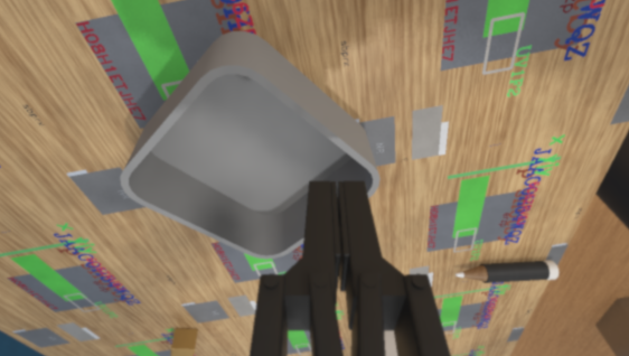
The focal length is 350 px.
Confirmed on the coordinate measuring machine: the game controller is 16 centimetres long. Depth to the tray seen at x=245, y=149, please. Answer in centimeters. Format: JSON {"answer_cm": 23.6}
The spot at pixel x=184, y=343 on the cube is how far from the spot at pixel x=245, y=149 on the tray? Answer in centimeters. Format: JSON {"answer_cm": 27.3}
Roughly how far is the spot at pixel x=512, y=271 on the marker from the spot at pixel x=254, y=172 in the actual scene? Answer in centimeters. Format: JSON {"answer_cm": 27.3}
